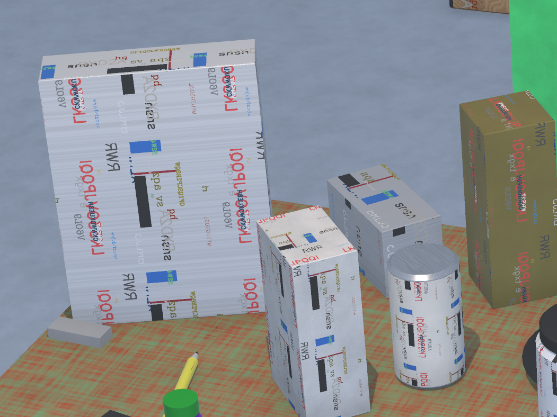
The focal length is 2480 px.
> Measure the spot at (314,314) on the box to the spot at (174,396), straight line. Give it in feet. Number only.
0.5
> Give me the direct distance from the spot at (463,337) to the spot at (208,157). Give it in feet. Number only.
1
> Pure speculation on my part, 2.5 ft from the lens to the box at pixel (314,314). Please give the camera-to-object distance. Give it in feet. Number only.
7.2
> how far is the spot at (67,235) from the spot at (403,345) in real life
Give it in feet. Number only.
1.2
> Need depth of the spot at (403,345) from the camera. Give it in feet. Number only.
7.4
